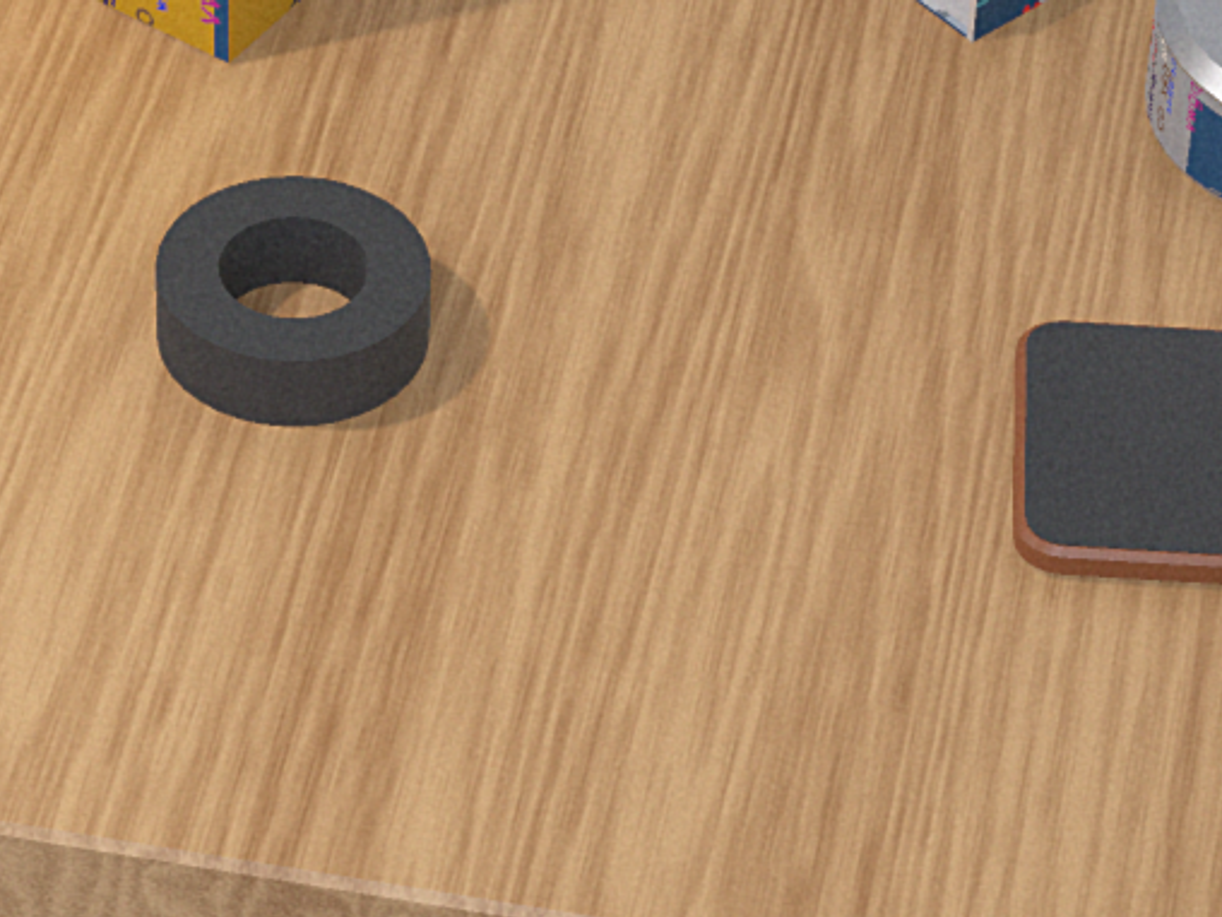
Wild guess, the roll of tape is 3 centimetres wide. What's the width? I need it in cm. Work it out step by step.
Depth: about 138.1 cm
Edge pixels: (157, 300), (429, 300)
Size in the image = 429 - 157 = 272 px
Focal length: about 6550 px
Actual size = depth * size in the image / focal length = 138.1 * 272 / 6550 = 5.7 cm
